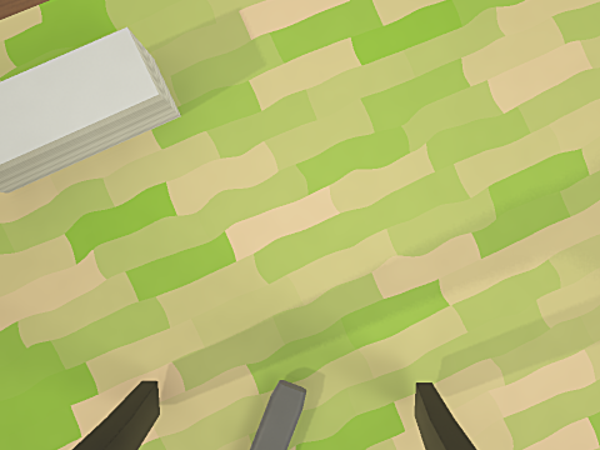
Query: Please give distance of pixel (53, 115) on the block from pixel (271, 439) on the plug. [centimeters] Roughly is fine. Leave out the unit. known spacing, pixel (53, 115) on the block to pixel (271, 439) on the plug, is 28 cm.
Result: 28
